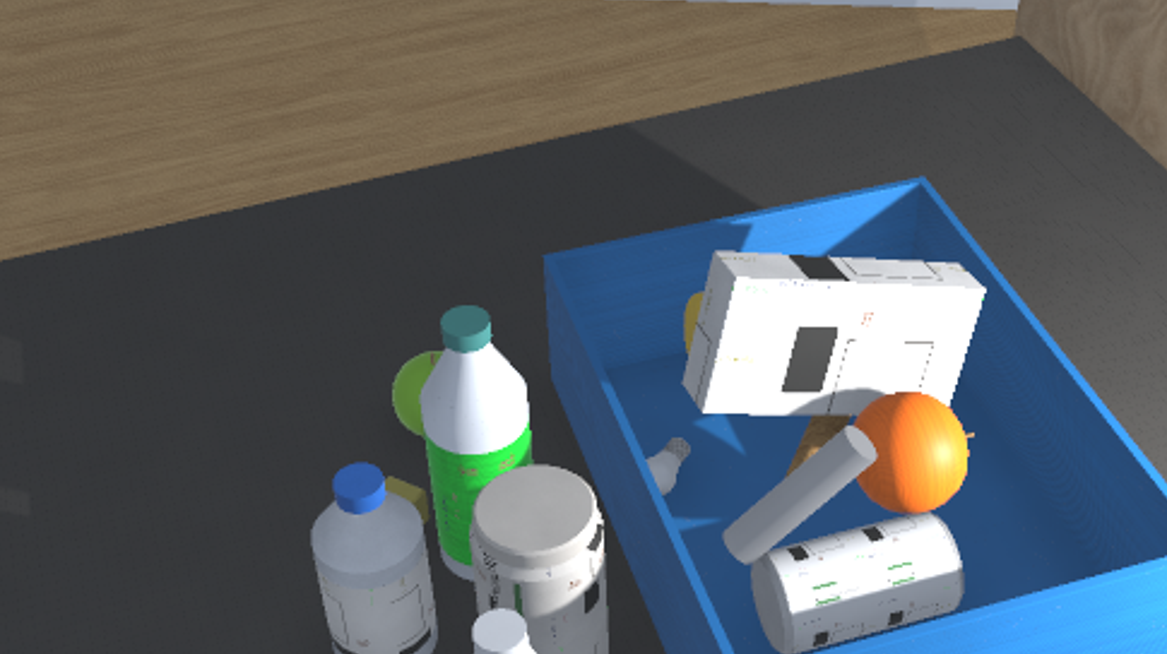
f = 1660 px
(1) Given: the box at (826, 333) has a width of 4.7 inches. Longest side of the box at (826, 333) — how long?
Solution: About 8.3 inches.
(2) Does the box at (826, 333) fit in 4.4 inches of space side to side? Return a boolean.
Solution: False
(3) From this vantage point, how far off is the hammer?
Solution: About 45.4 inches.
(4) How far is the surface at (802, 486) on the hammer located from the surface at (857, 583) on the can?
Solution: About 3.3 inches.
